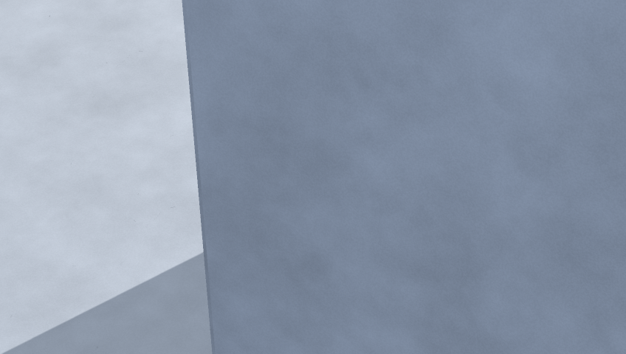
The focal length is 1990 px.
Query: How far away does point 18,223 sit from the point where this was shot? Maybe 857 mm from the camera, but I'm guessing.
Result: Somewhere near 1125 mm.
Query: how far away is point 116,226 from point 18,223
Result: They're about 56 mm apart.
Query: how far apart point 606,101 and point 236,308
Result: It comes to 248 mm.
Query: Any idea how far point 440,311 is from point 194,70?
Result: Looks like 149 mm.
